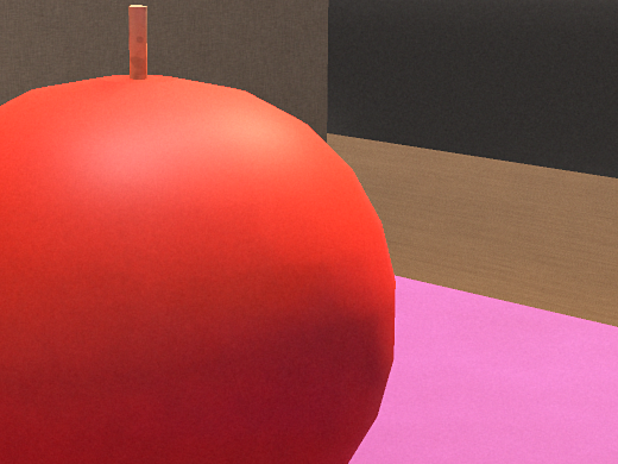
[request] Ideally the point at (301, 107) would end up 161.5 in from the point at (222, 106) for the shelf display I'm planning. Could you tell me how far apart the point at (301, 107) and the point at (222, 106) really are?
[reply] About 206.2 in
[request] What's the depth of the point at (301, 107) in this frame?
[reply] About 214.1 in
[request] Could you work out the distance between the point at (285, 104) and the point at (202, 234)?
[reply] About 203.8 in
